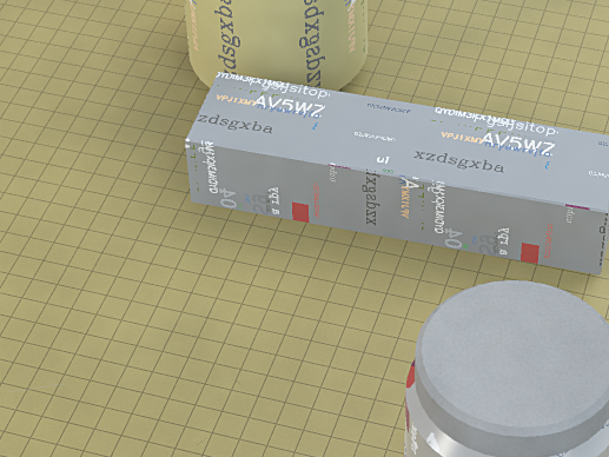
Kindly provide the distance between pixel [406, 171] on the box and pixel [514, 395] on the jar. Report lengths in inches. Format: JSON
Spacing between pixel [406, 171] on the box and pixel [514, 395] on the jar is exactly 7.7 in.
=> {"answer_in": 7.7}
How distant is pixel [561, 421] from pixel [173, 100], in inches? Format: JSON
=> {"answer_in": 12.3}
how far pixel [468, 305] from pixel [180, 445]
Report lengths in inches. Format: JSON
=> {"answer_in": 6.1}
